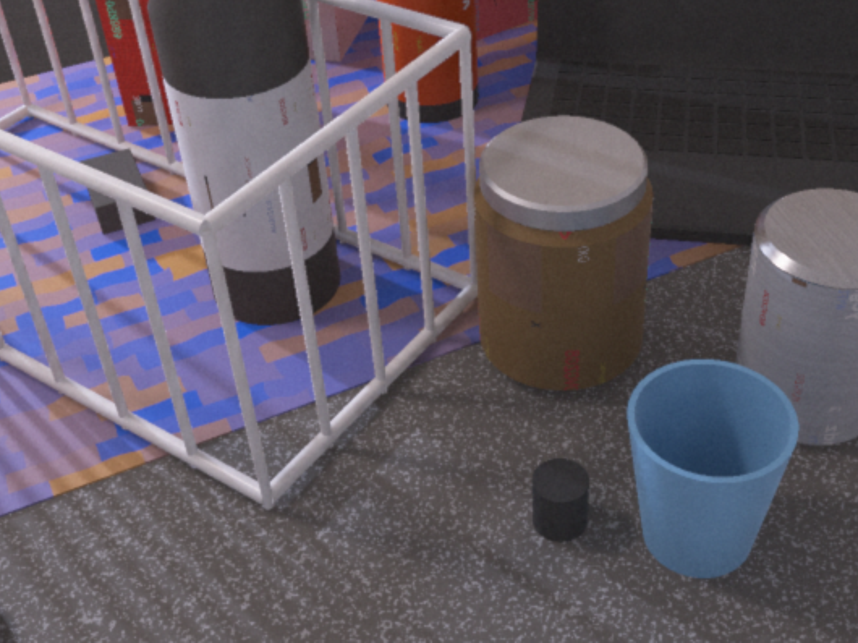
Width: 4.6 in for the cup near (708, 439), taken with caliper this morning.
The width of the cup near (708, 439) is 4.6 in.
